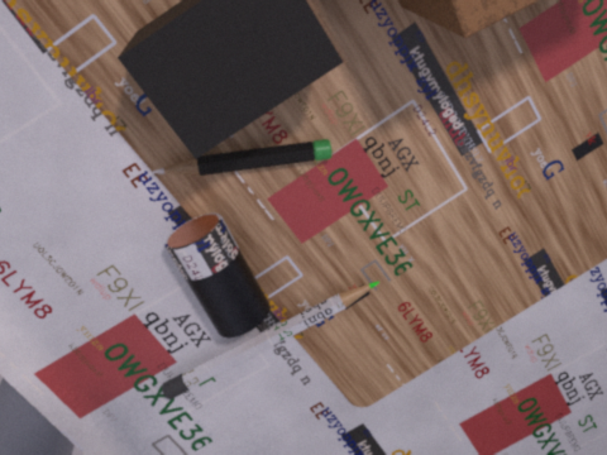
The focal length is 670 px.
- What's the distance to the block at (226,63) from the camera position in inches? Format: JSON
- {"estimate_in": 10.7}
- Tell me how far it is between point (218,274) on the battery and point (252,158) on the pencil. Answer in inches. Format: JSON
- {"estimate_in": 2.5}
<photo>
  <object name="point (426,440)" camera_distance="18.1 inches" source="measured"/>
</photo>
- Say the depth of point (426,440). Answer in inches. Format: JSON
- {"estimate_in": 18.1}
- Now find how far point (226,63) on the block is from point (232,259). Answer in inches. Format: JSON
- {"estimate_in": 4.6}
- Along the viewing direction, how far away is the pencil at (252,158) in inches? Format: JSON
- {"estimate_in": 13.8}
